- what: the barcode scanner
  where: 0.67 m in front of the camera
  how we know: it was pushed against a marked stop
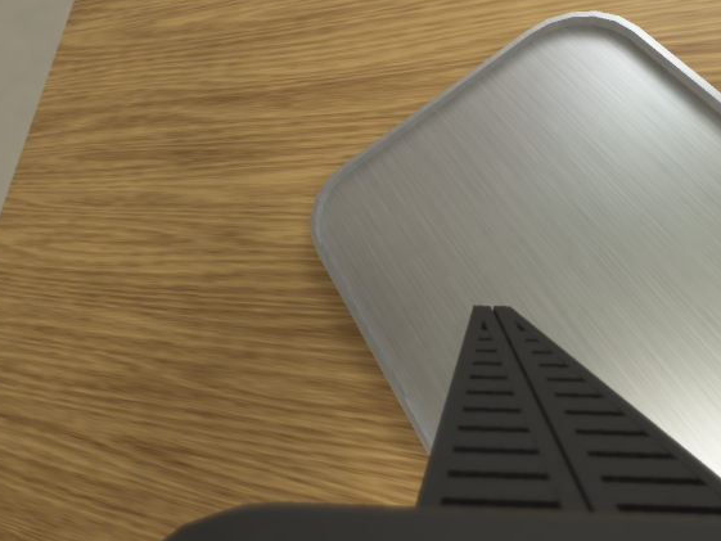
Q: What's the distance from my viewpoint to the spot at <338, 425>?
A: 0.272 m or so.
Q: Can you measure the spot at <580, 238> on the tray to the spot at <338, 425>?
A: Just about 0.179 m.
